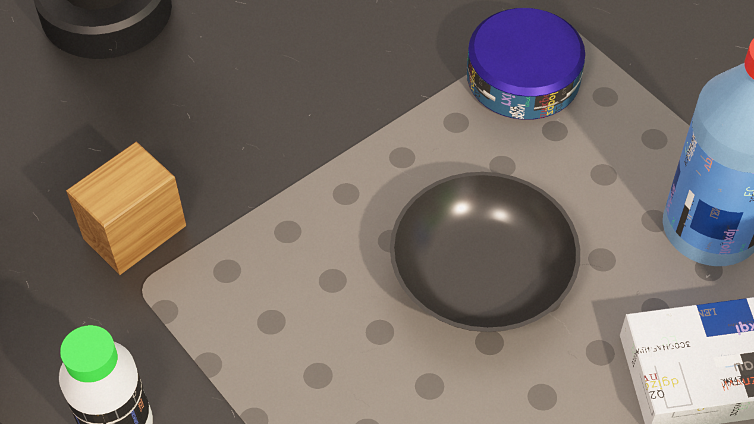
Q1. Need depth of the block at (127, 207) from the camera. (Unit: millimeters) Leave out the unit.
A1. 836

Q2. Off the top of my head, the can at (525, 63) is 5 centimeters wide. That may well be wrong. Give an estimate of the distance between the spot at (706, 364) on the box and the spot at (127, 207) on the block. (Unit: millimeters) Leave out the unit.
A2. 379

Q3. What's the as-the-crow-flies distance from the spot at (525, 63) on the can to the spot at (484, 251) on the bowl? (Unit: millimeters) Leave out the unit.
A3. 148

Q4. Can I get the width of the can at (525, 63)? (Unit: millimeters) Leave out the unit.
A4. 83

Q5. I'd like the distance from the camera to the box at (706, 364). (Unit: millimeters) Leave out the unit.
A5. 804

